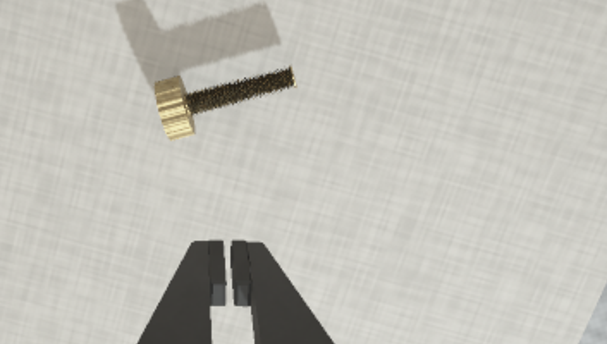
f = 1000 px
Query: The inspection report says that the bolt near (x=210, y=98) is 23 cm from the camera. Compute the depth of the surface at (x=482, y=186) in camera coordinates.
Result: Approx. 25.1 cm
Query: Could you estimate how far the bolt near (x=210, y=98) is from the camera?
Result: 23 cm
